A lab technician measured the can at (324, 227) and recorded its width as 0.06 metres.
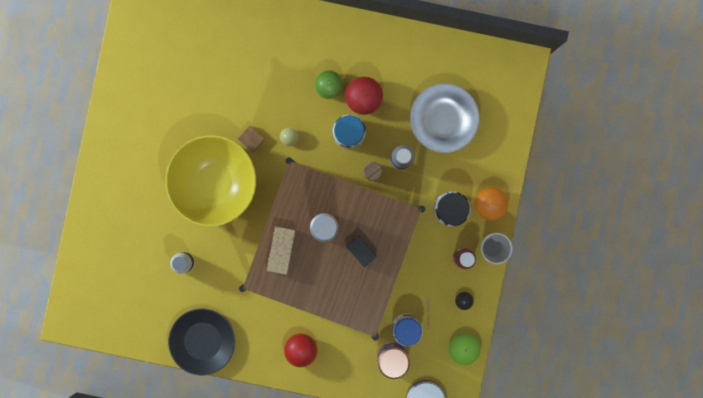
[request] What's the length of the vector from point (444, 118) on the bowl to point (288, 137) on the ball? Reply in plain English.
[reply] I get 0.39 metres.
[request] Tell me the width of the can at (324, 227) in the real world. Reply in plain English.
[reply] Based on your figure, 0.06 metres.
